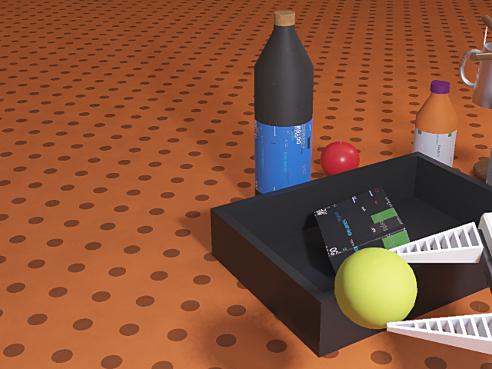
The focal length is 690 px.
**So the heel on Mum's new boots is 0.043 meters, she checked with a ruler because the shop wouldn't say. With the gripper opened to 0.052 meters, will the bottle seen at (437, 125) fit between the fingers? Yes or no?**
no

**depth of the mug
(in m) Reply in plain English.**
It's roughly 1.228 meters from the lens.

